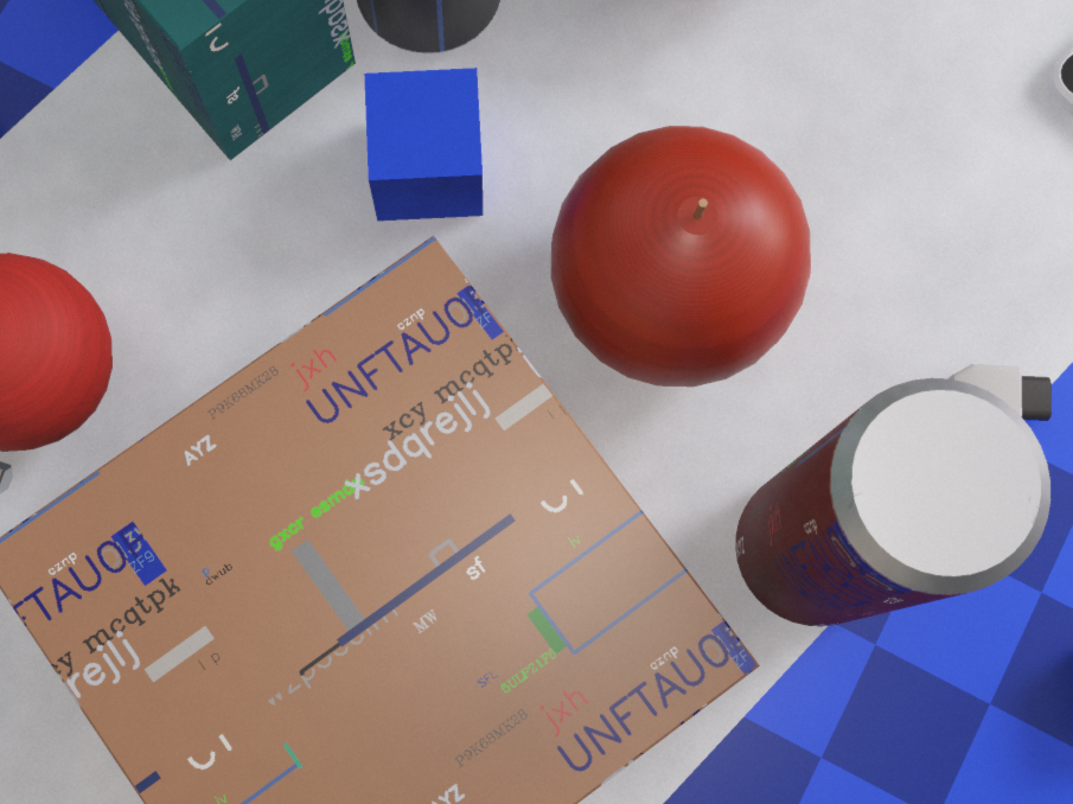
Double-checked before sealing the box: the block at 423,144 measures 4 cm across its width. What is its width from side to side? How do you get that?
Physical size = 4.0 cm, as given
No estimate is needed, so the answer is 4.0 cm.
